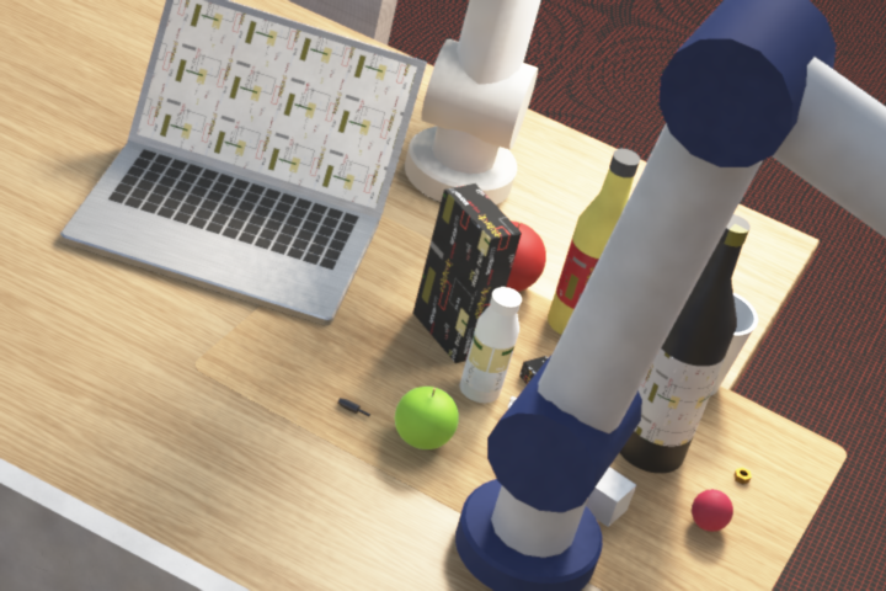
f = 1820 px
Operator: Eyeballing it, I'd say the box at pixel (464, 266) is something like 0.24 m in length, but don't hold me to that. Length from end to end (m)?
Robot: about 0.18 m
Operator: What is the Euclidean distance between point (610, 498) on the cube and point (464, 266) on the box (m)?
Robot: about 0.3 m
